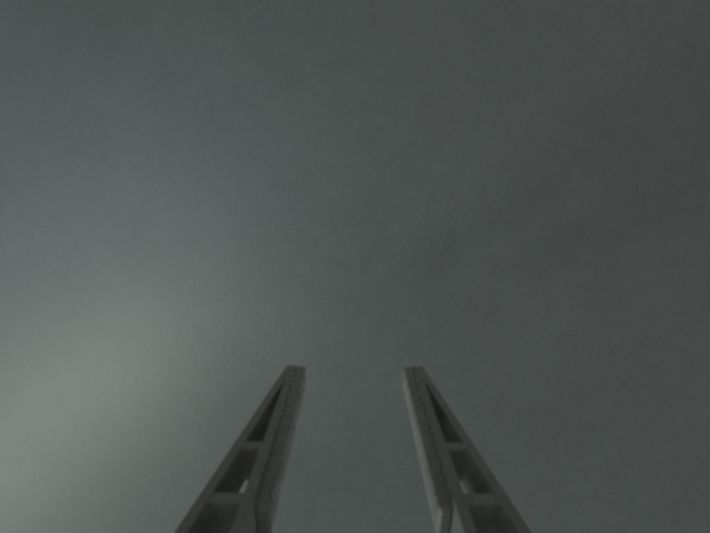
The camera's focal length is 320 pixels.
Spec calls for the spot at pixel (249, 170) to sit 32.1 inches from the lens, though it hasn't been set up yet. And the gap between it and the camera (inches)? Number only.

3.8

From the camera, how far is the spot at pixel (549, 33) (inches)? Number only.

3.3

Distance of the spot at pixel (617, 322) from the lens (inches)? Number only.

4.2

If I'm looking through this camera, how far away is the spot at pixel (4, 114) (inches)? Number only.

3.6

